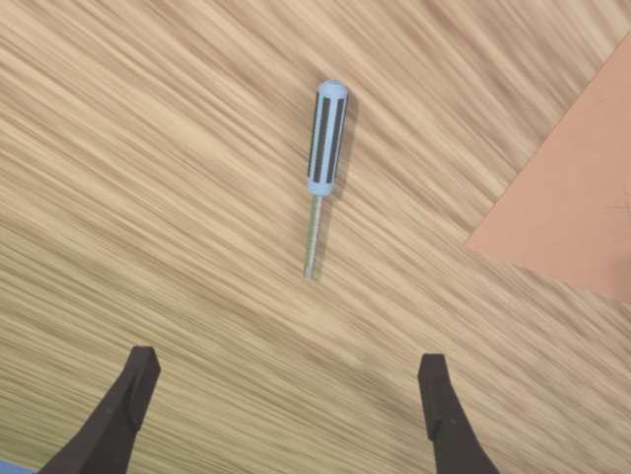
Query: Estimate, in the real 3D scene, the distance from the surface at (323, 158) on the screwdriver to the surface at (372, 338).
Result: My estimate is 15 cm.
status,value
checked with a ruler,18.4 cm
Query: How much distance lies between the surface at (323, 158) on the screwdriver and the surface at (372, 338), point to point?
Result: It's 18.4 cm.
